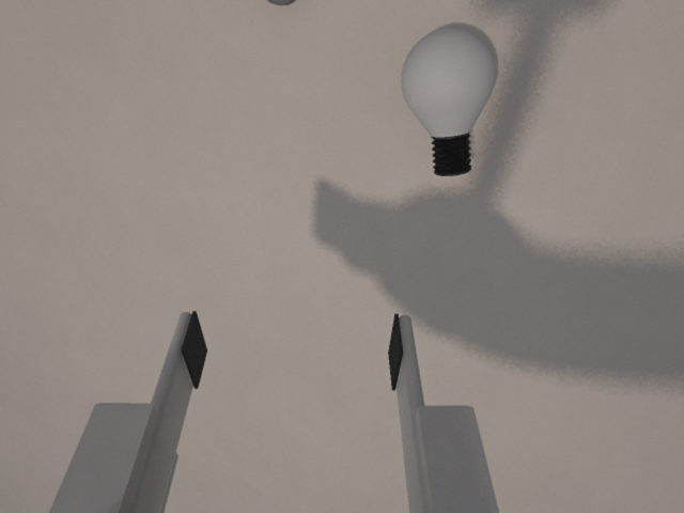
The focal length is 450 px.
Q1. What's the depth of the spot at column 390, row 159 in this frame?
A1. approximately 22.7 centimetres

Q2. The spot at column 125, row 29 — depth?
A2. approximately 24.3 centimetres

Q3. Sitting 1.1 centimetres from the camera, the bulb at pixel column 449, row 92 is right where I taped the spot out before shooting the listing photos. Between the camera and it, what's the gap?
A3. 1.1 centimetres can't be right. It looks like about 17 centimetres.

